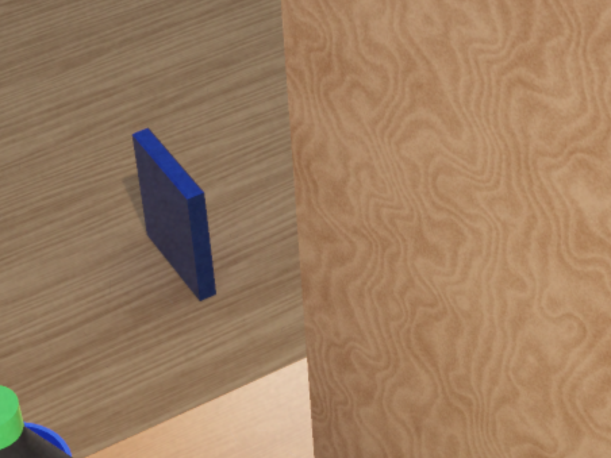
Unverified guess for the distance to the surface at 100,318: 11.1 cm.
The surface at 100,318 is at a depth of 270.6 cm.
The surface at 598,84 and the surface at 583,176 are 4.5 cm apart.
